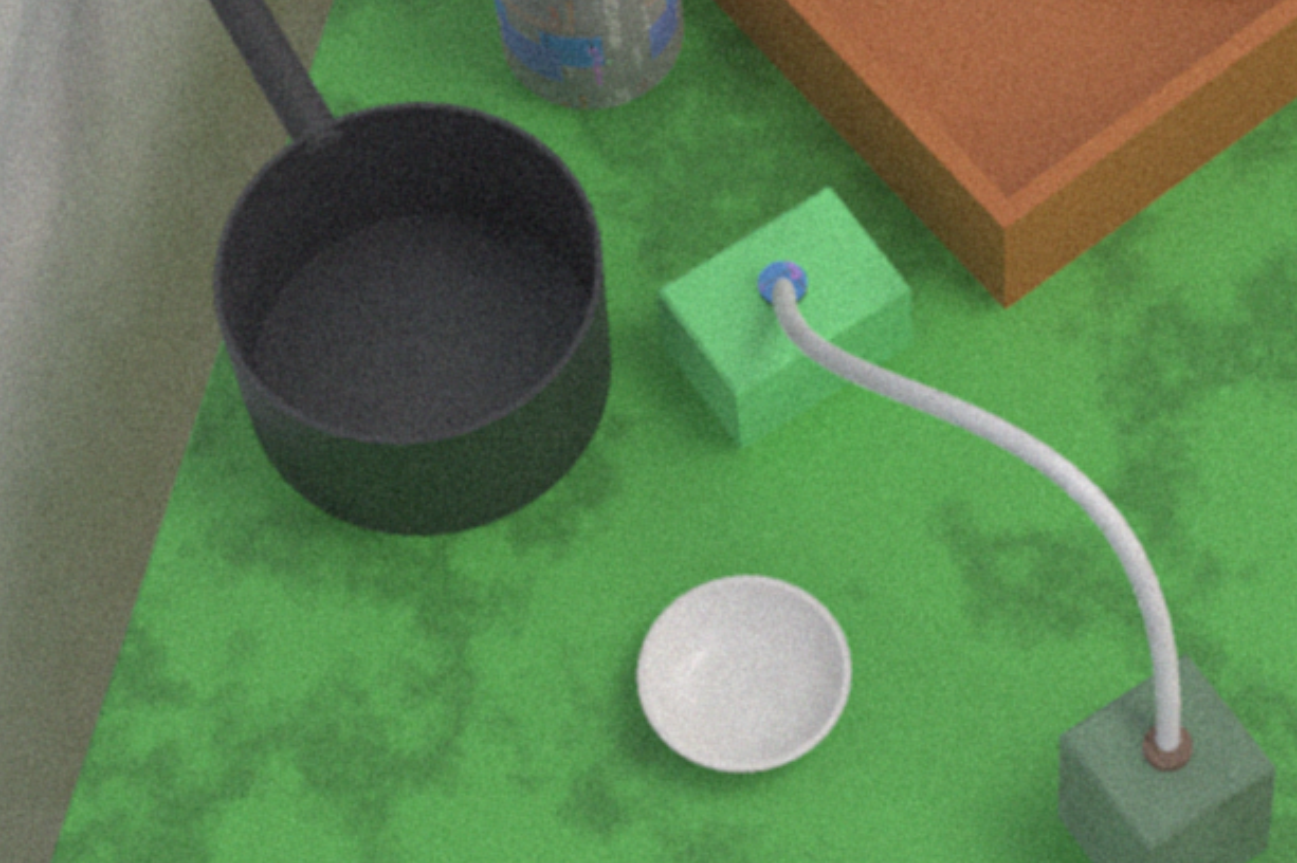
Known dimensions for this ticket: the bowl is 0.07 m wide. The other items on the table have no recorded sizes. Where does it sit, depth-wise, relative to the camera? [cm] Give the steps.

True span = 7.0 cm (given)
Edges: (671, 745), (815, 602)
Span in pixels = √((815 − 671)² + (745 − 602)²) = 203 px
Focal length ≈ 5220 px
Distance from the camera = focal length × true span / span in pixels = 5220 × 7.0 / 203 = 180.0 cm
